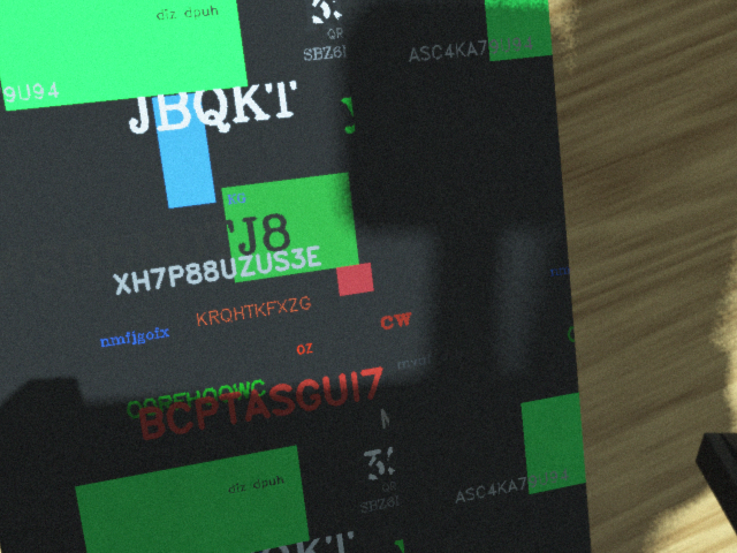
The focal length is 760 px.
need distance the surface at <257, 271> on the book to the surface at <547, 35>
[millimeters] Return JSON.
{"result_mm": 73}

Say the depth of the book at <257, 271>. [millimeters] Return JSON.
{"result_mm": 143}

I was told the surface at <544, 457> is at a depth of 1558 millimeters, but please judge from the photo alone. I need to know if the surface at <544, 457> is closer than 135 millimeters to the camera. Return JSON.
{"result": false}

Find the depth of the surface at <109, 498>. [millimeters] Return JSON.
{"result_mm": 142}

